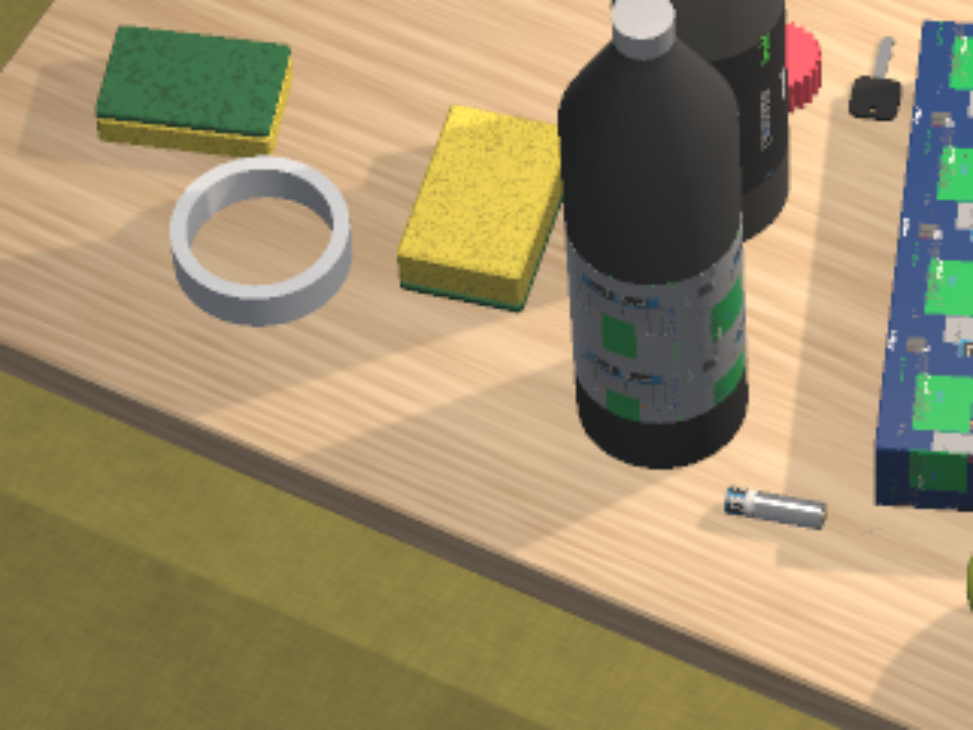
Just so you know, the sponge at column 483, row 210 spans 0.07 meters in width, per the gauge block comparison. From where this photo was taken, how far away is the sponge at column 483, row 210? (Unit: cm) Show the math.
Real size = 7.0 cm (given)
Endpoints: (423, 186), (551, 233)
Apparent size = √((551 − 423)² + (233 − 186)²) = 136 px
Focal length ≈ 7420 px
Depth = focal length × real size ÷ apparent size = 7420 × 7.0 ÷ 136 = 381.9 cm
